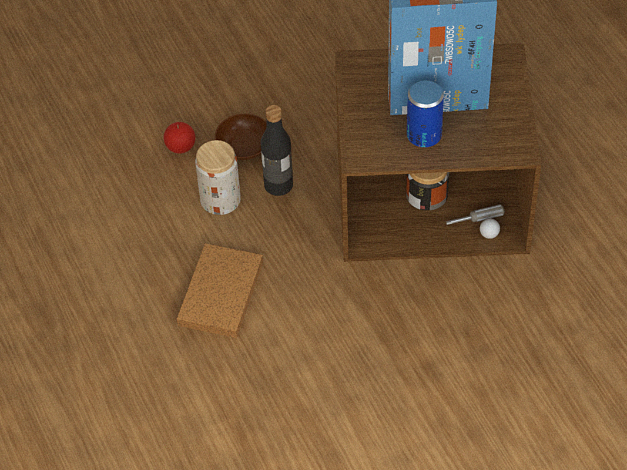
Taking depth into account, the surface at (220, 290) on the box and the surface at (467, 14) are 0.73 m apart.
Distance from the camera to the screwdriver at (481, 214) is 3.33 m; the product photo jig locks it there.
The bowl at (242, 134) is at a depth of 3.5 m.
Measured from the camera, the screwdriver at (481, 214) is 3.33 m away.
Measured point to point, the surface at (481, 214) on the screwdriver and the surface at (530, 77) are 0.4 m apart.
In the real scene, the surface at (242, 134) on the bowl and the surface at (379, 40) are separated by 0.38 m, point to point.
